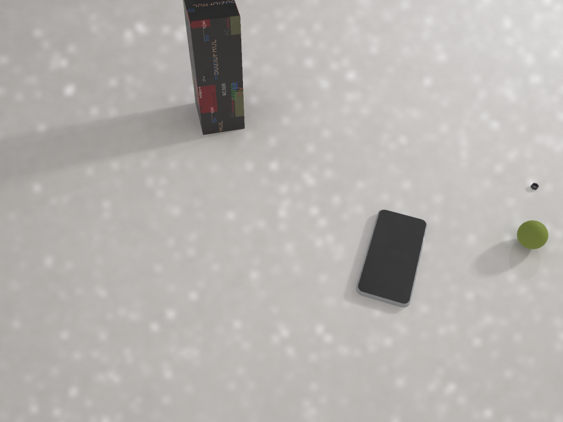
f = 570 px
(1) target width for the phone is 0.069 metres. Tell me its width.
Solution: 0.071 metres
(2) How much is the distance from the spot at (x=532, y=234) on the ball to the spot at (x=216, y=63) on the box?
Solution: 0.499 metres
